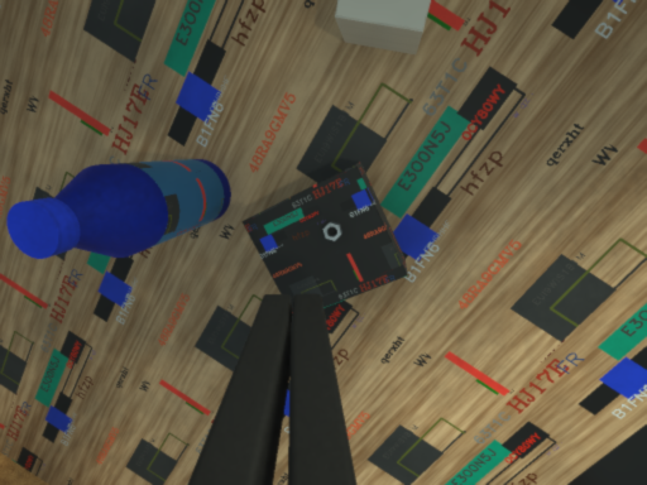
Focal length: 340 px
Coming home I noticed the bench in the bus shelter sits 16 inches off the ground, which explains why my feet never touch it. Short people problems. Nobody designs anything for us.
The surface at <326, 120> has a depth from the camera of 11.5 inches.
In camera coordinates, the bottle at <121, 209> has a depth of 7.9 inches.
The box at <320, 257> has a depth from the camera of 10.9 inches.
